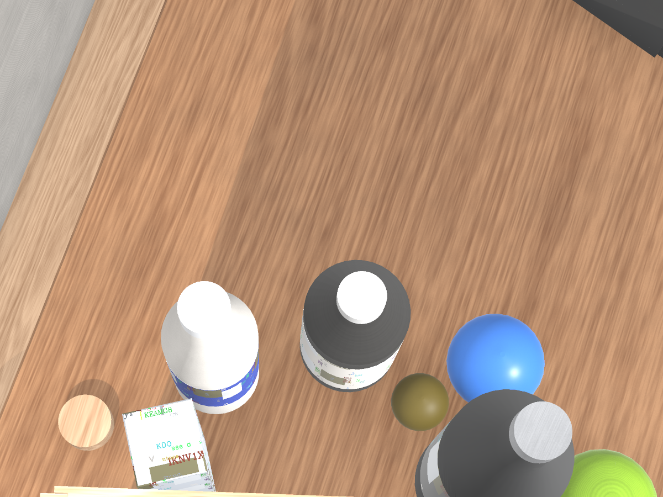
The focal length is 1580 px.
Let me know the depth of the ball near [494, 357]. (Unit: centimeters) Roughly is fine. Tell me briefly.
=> Somewhere near 105 centimeters.
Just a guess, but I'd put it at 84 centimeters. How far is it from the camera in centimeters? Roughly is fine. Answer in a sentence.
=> The depth is 105 centimeters.
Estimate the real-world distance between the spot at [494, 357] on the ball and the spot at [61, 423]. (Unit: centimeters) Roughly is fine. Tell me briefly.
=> Around 30 centimeters.
